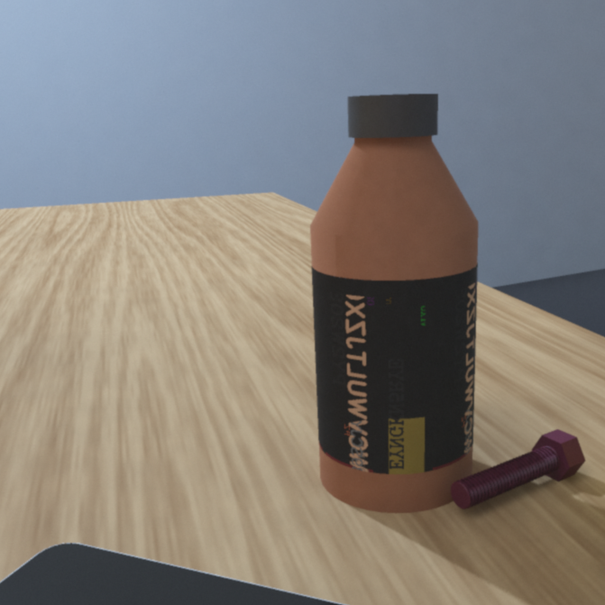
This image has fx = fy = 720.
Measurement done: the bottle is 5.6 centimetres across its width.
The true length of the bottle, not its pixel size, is 14 centimetres.
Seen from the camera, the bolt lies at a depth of 26.3 centimetres.
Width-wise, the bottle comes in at 5.6 centimetres.
